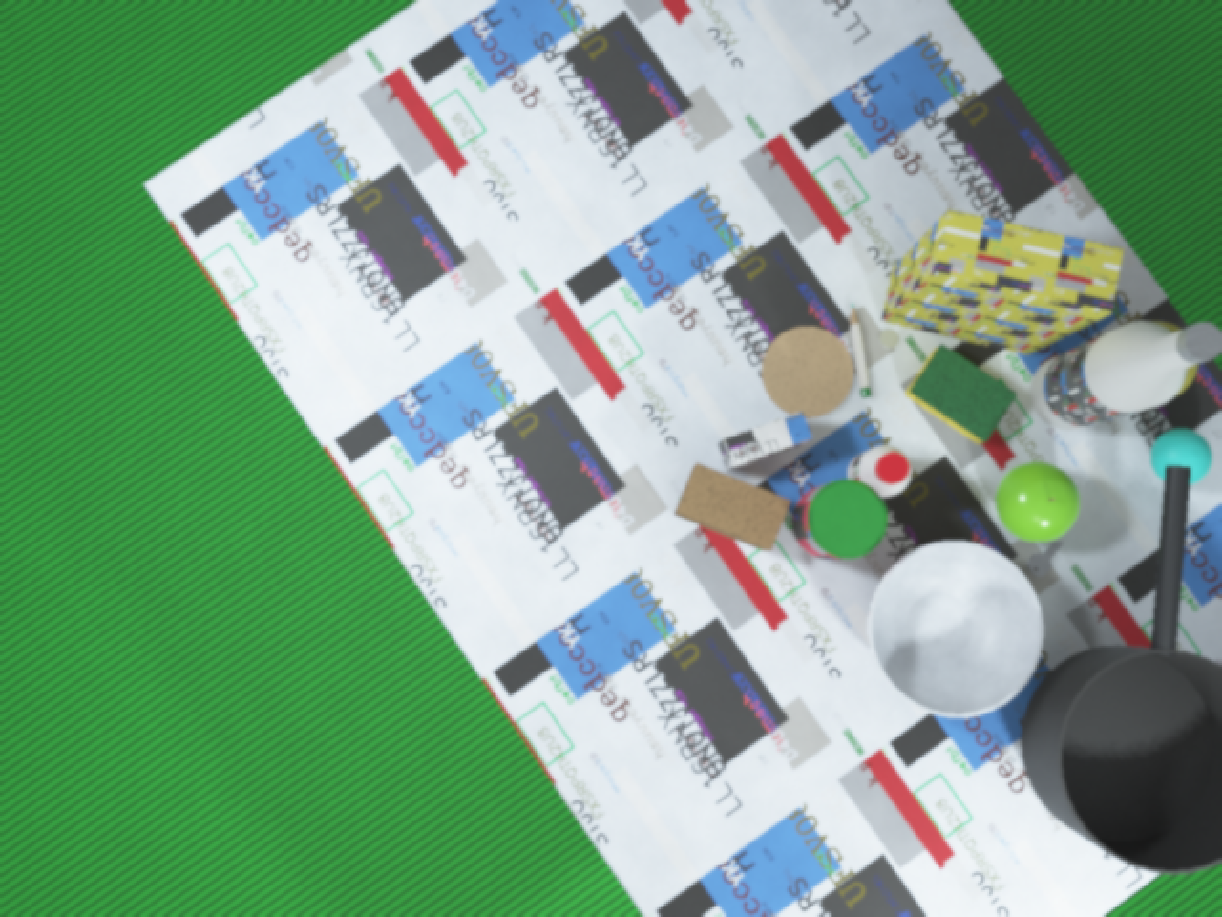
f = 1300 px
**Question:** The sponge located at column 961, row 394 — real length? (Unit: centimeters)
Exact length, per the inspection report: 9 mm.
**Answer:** I think there's been a mix-up: it looks like 9 cm, not 9 mm.

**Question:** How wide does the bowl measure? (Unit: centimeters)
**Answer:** 16 cm wide.

